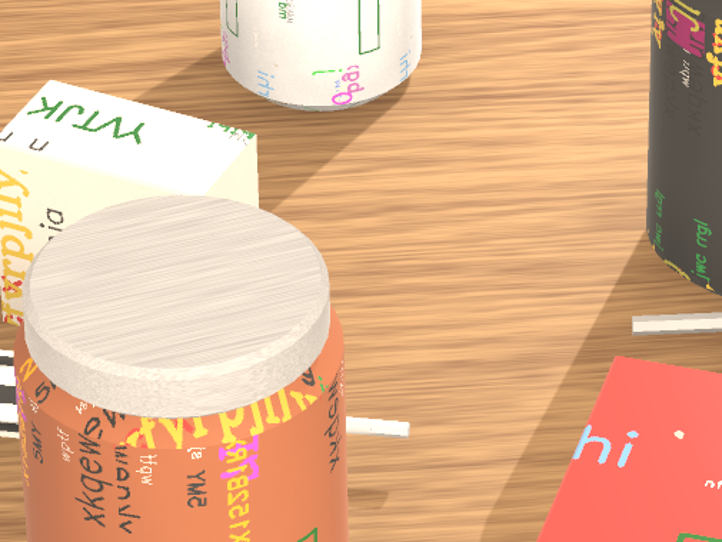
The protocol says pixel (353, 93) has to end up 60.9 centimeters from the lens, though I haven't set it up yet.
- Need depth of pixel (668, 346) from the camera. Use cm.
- Around 128.5 centimeters.
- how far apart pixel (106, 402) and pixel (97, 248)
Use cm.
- Around 4.8 centimeters.
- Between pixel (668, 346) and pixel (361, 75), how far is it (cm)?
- Around 14.5 centimeters.
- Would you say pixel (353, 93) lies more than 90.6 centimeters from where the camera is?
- Yes.
